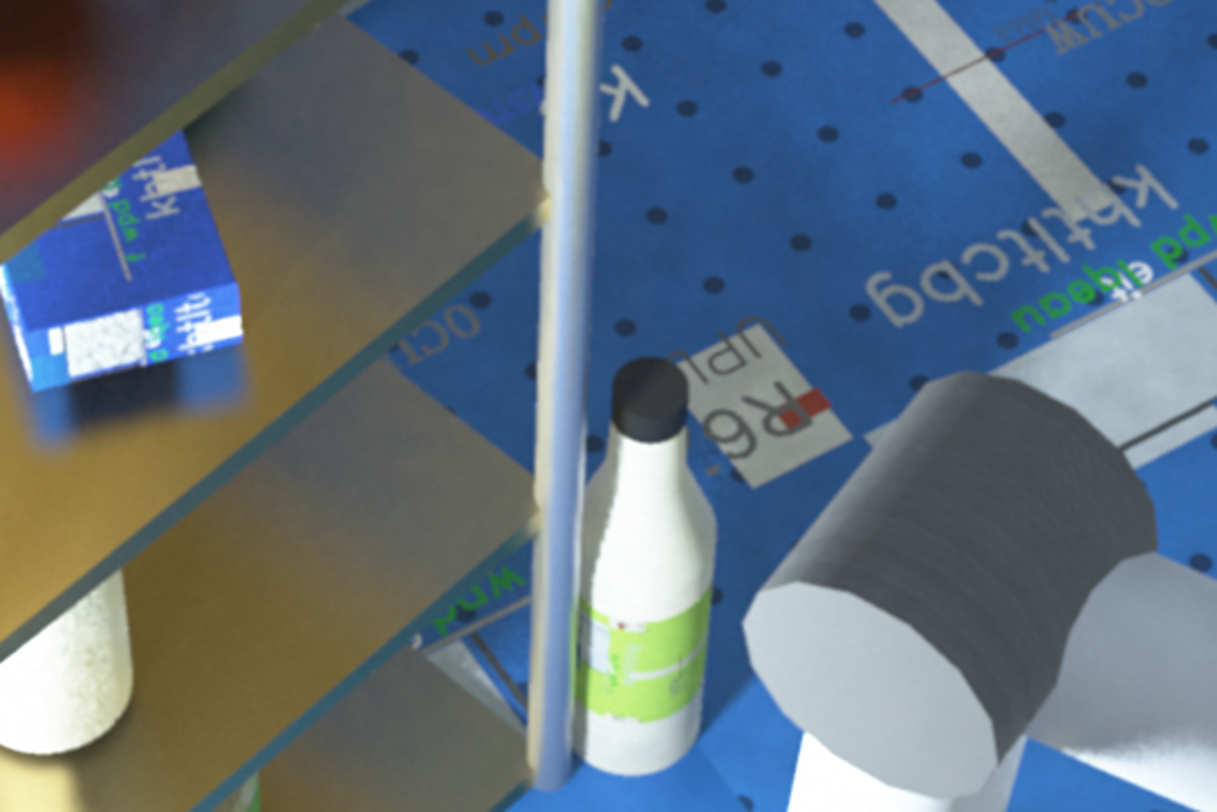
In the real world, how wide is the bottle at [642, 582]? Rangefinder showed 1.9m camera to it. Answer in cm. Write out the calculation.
Depth = 190.0 cm (given)
Opposite edges: (582, 563), (712, 569)
Apparent size = √((712 - 582)² + (569 - 563)²) = 130 px
Focal length ≈ 4260 px
Real size = depth · apparent size / focal length = 190.0 · 130 / 4260 = 5.8 cm
